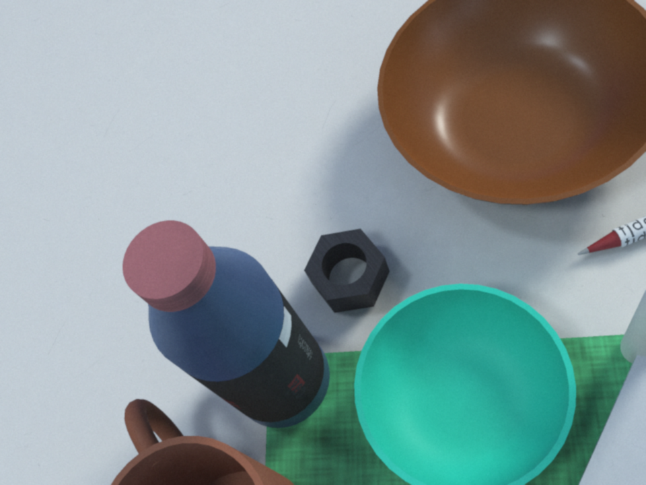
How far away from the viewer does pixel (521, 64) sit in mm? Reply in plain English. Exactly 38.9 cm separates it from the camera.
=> Seen from the camera, pixel (521, 64) lies at a depth of 389 mm.
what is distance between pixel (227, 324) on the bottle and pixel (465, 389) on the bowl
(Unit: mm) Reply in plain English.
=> The direct distance between pixel (227, 324) on the bottle and pixel (465, 389) on the bowl works out to 129 mm.
